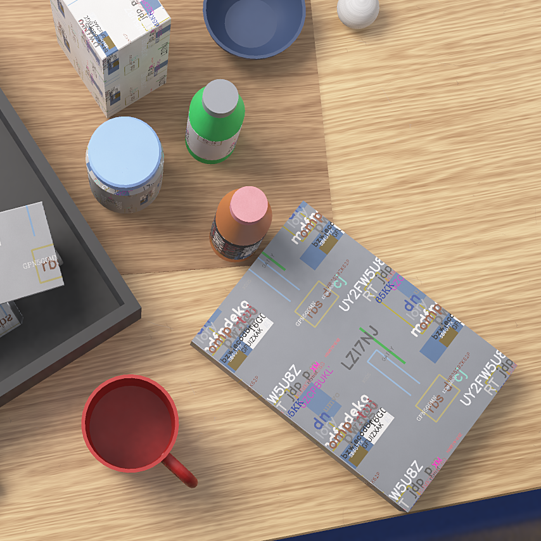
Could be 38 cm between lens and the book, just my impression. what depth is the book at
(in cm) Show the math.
True size ~ 24.0 cm
Edges: (244, 273), (461, 440)
Apparent size = sqrt((461 - 244)**2 + (440 - 273)**2) = 274 px
Focal length ~ 1150 px
Depth = focal length * true size / apparent size = 1150 * 24.0 / 274 = 100.7 cm
